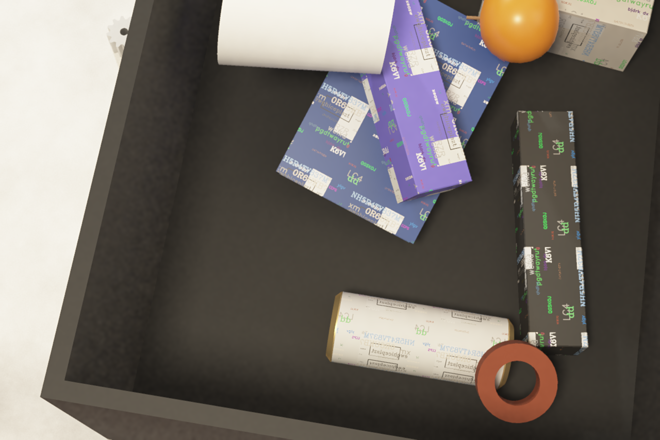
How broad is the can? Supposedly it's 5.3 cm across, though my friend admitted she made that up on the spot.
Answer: 5.2 cm
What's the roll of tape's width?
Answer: 5.6 cm
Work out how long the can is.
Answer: 11.4 cm
